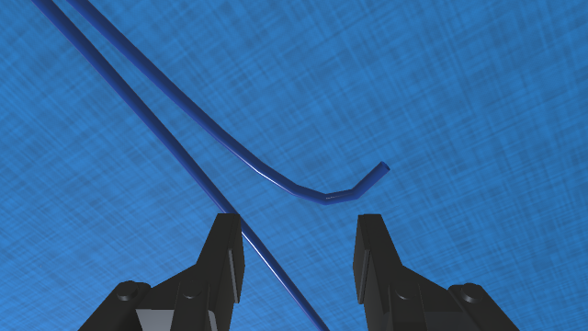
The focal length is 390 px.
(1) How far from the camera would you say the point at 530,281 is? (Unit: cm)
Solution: approx. 24.7 centimetres
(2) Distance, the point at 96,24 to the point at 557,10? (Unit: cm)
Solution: approx. 19.4 centimetres
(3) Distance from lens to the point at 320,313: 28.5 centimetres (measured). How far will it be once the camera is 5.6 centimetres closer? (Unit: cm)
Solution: 22.9 centimetres
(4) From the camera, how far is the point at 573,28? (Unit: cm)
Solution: approx. 17.8 centimetres
